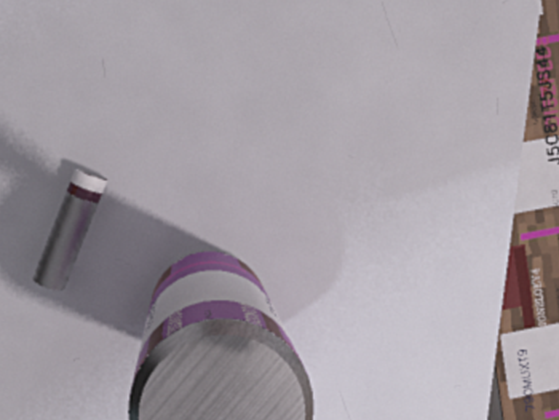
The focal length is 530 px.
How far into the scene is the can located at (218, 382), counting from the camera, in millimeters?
~186 millimeters
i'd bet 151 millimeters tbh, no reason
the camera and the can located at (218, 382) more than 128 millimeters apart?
yep
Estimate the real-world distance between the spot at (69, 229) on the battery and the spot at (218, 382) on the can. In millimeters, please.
~132 millimeters
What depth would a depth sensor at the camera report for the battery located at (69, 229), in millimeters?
~270 millimeters
